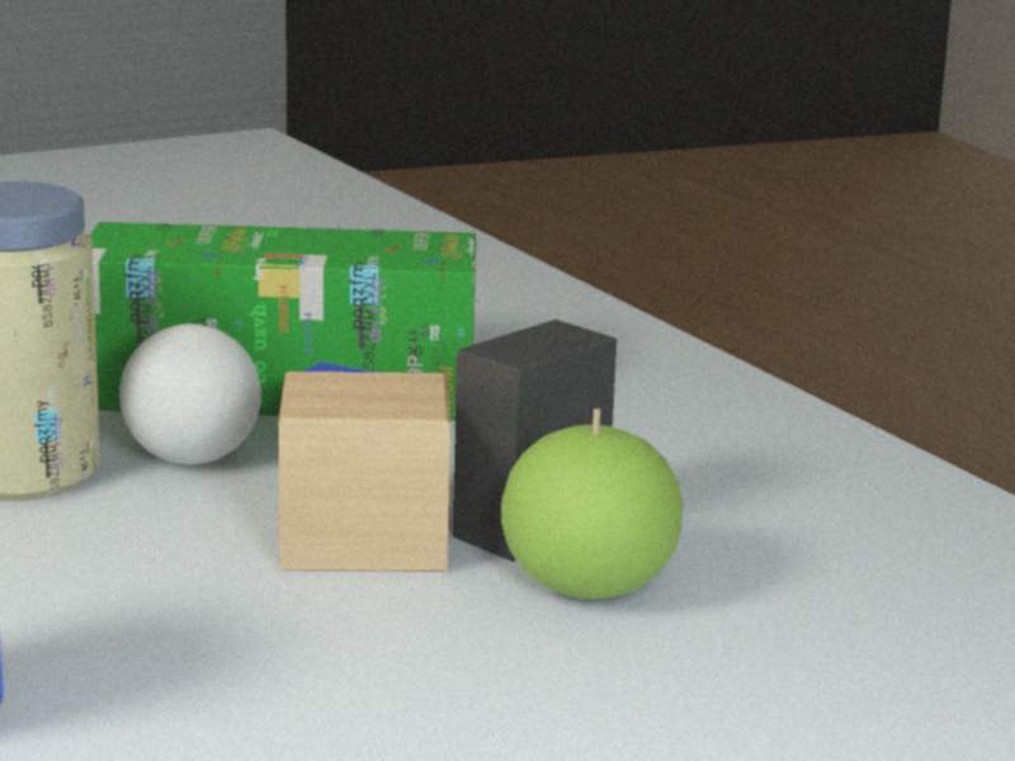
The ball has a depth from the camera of 38.6 inches.
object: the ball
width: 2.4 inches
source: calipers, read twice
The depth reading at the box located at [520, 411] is 35 inches.
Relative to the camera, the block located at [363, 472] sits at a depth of 34.7 inches.
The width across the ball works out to 2.4 inches.
